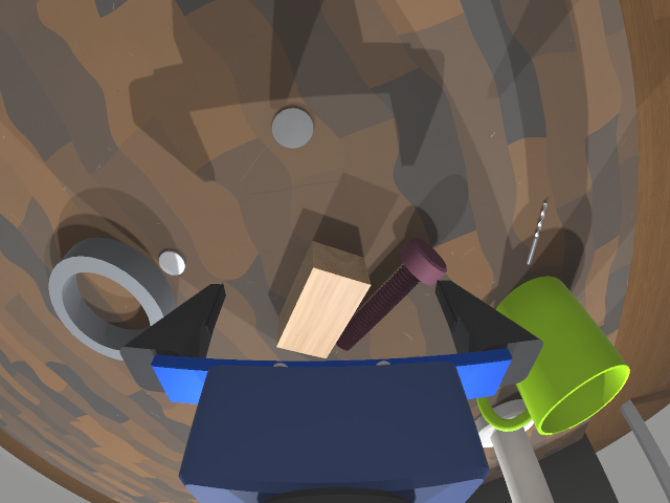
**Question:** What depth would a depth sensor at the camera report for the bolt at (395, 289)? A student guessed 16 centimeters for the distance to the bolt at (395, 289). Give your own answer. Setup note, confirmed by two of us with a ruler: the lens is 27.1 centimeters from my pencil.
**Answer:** around 21.7 centimeters

